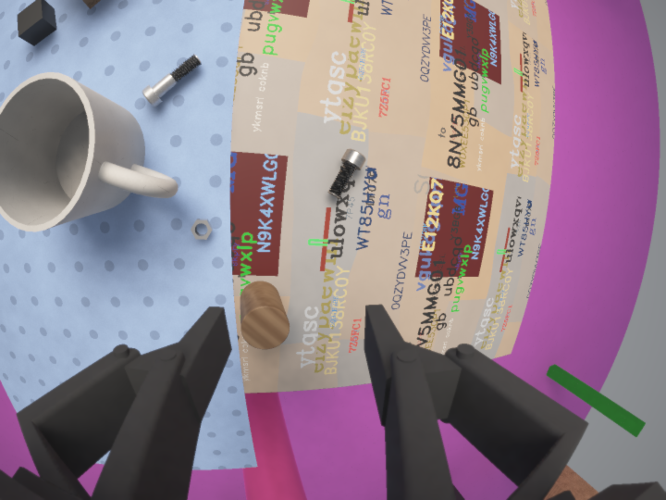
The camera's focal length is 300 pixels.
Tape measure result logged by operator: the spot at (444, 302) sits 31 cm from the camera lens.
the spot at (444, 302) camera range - 31 cm
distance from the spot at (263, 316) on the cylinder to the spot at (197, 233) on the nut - 8 cm
